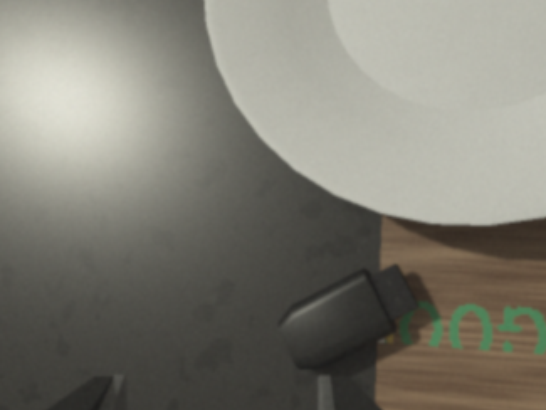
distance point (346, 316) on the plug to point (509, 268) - 49 millimetres
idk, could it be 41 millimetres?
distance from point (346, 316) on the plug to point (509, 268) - 49 millimetres
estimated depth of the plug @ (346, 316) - 241 millimetres
